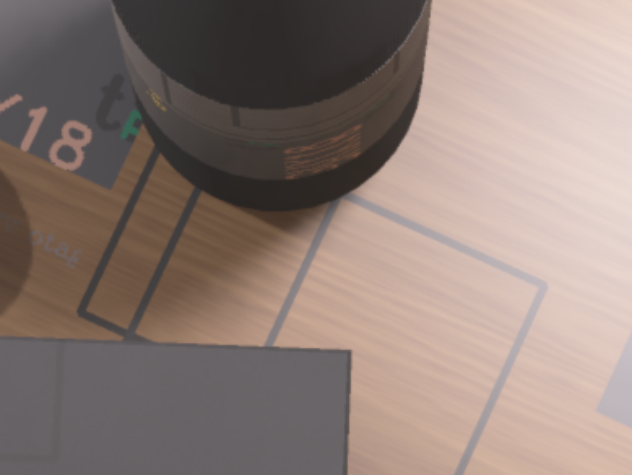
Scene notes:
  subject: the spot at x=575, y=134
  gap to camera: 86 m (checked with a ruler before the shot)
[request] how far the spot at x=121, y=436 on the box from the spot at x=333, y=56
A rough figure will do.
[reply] Somewhere around 10 cm.
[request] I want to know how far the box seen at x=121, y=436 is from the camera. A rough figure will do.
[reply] I'd say 78 cm.
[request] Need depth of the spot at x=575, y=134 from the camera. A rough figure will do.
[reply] It looks closer to 86 cm, so I'd double-check that 86 m.
